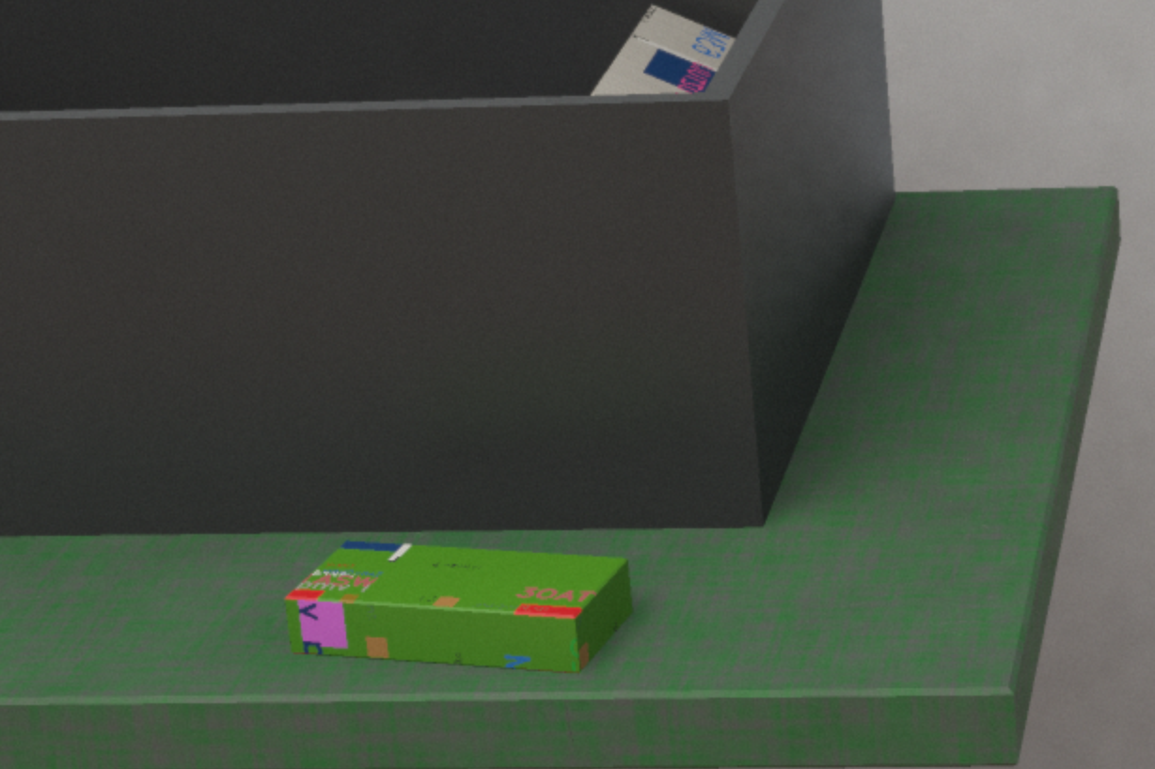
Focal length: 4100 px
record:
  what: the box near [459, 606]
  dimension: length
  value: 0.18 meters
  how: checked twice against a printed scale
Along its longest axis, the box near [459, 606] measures 0.18 meters.
